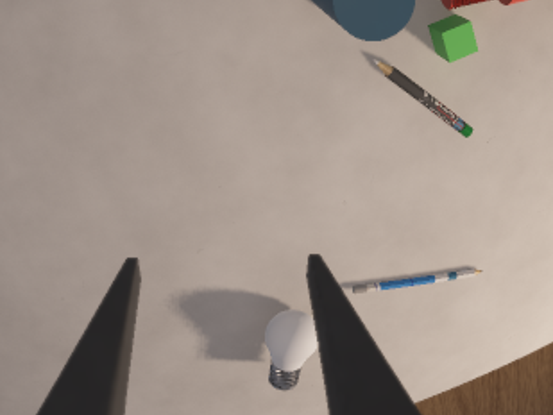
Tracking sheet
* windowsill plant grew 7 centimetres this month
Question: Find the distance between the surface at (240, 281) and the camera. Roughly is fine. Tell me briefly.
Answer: Roughly 43 centimetres.

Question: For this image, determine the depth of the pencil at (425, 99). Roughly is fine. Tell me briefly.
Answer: That's 36 centimetres.

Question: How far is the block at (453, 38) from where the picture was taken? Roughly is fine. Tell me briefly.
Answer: Its depth is about 33 centimetres.

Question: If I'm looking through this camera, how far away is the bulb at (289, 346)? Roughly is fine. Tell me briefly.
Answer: Maybe 42 centimetres.

